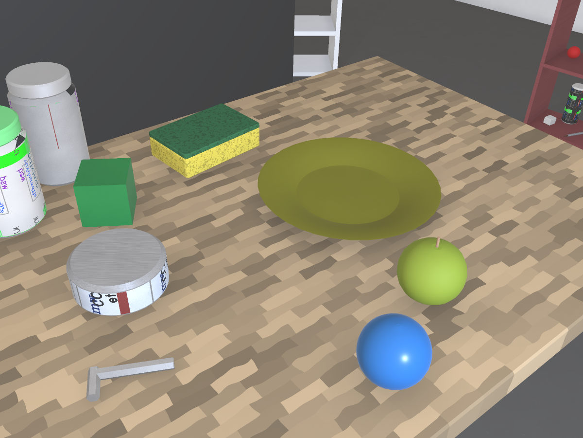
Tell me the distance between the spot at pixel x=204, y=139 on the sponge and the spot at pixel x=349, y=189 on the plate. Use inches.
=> roughly 6.9 inches
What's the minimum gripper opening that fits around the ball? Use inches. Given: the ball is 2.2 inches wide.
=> 2.2 inches
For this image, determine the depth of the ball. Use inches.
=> roughly 17.3 inches
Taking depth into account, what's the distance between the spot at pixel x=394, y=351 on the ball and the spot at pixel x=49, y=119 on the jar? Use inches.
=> roughly 16.8 inches
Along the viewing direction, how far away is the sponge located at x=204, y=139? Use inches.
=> roughly 27.9 inches
